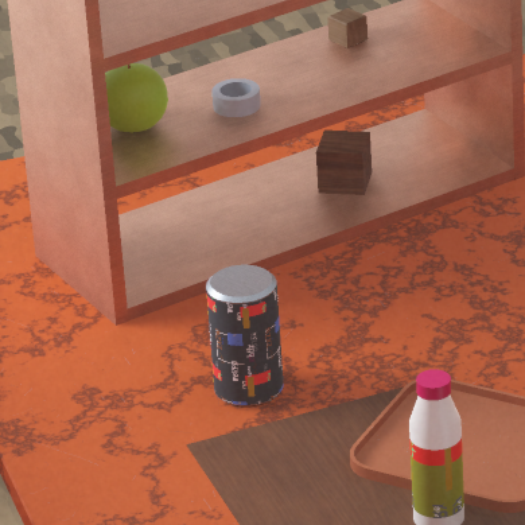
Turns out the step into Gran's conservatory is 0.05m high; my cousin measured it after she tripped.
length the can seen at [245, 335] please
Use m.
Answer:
~0.13m
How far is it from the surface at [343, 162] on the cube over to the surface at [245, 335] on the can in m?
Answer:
~0.39m
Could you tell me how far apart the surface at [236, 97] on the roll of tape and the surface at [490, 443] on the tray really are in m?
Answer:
~0.48m
